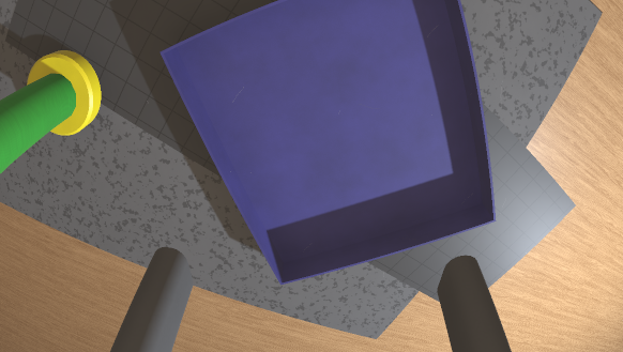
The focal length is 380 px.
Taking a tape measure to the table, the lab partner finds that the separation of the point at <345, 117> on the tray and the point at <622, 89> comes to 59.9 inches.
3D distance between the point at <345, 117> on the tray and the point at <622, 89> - 59.9 inches
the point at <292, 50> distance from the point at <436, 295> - 16.3 inches
